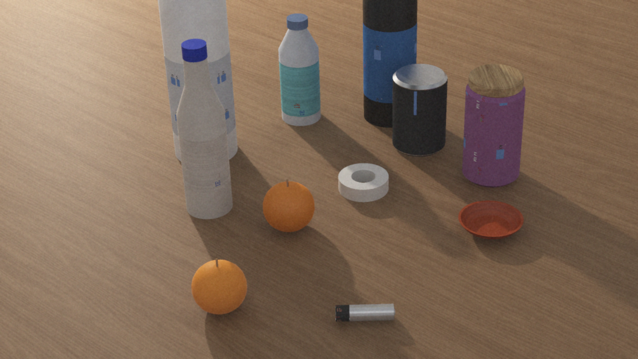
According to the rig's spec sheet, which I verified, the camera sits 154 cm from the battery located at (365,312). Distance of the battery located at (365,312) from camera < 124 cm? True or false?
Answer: False.
